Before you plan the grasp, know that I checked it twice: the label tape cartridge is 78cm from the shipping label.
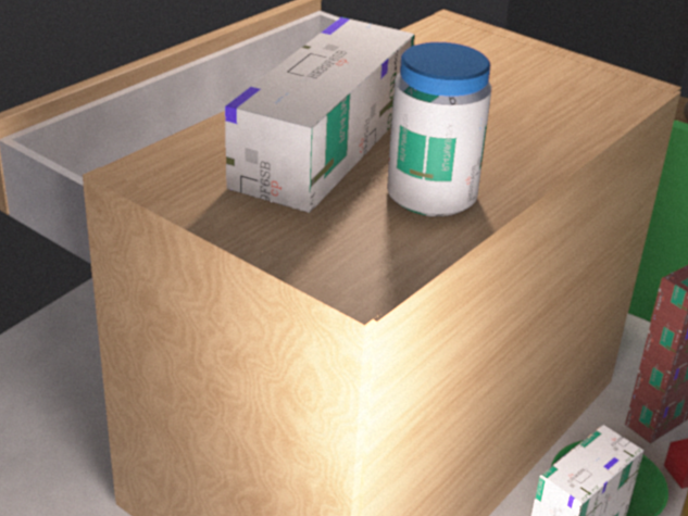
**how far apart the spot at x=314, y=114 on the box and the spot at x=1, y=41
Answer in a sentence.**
It comes to 361.5cm.

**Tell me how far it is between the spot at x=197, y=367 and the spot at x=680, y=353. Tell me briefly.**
About 51.1cm, straight-line.

